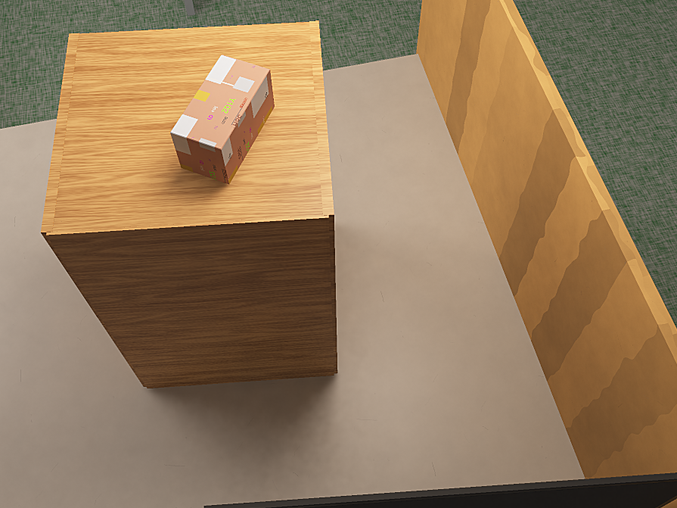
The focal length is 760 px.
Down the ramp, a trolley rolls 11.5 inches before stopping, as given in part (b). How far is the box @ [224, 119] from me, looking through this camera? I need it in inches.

34.5 inches

